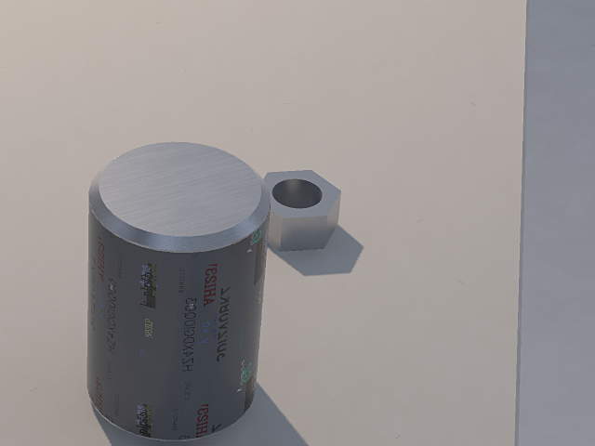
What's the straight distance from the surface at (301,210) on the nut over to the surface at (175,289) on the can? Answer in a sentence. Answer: As the crow flies, the surface at (301,210) on the nut to the surface at (175,289) on the can is 17.2 cm.
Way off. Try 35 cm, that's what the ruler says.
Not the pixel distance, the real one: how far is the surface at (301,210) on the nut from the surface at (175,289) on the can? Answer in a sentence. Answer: The vector from the surface at (301,210) on the nut to the surface at (175,289) on the can has a length of 35 cm.
